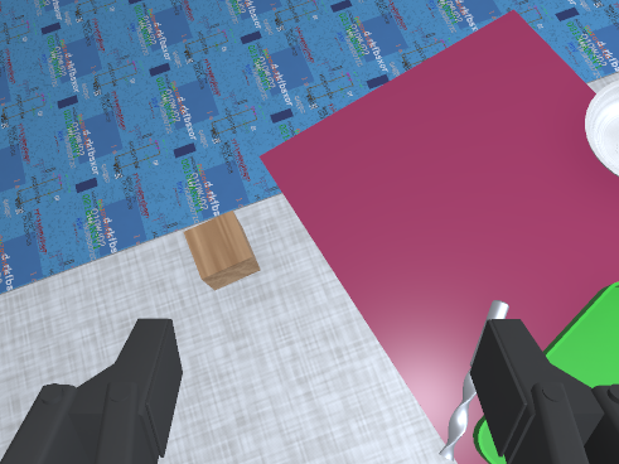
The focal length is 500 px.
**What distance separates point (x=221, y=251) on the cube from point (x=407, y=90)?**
~21.6 cm

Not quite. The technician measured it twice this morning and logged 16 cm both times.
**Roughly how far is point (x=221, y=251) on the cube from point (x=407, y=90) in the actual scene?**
16 cm

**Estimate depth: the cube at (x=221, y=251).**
~26.4 cm

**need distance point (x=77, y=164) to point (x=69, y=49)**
~29.3 cm

